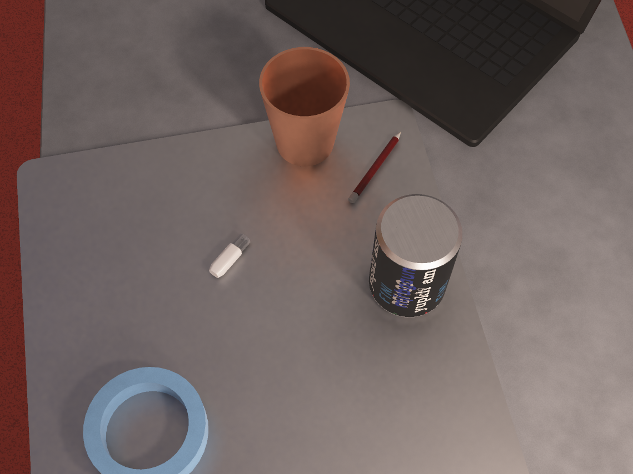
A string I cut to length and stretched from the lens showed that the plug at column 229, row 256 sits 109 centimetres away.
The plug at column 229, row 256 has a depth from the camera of 109 centimetres.
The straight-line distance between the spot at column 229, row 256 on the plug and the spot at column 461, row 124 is 38 centimetres.
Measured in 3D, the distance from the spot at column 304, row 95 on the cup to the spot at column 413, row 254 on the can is 33 centimetres.
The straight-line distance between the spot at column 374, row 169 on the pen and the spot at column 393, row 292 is 22 centimetres.
